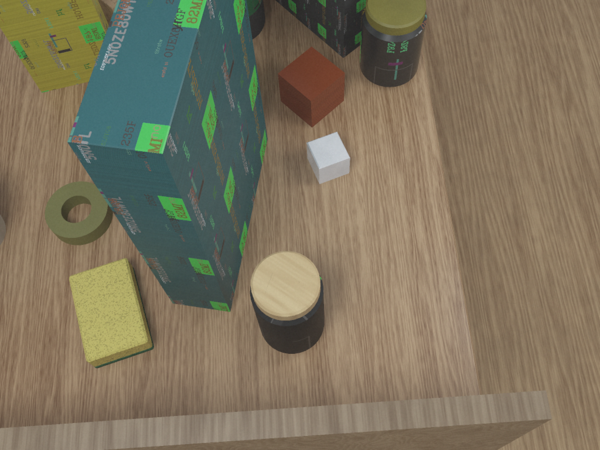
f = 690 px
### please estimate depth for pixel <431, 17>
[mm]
approximately 1854 mm

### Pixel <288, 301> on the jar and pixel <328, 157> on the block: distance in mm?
approximately 206 mm

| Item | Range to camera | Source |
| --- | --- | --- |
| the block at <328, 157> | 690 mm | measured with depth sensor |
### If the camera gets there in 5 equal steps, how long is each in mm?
138 mm

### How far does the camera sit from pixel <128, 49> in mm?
approximately 425 mm

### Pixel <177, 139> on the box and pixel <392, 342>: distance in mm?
approximately 320 mm

